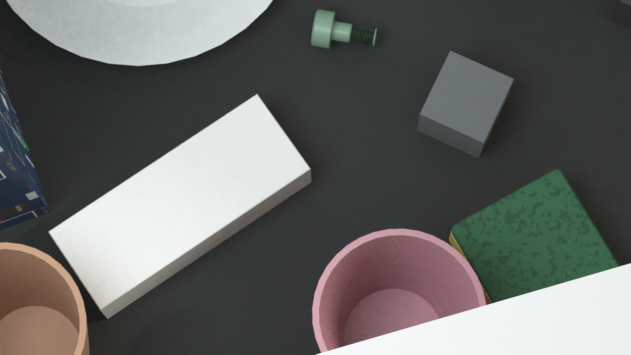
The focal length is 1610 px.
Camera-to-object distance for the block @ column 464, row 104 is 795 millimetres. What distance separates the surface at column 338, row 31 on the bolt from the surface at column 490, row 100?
87 millimetres
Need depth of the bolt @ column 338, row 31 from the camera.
821 millimetres
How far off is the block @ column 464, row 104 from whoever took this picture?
795 millimetres
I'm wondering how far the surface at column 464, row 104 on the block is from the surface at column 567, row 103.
63 millimetres
